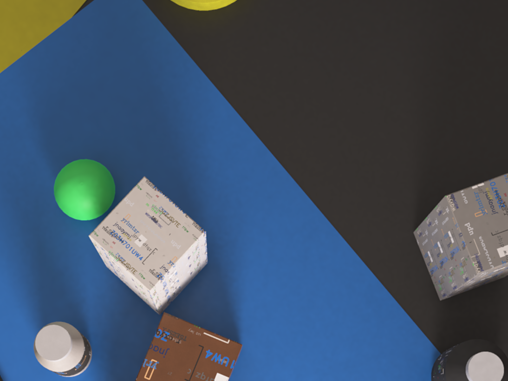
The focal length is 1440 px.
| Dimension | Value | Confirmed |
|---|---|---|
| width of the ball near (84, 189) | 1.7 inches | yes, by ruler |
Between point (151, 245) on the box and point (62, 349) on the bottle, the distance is 3.8 inches.
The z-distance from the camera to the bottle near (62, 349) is 36.8 inches.
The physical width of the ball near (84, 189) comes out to 1.7 inches.
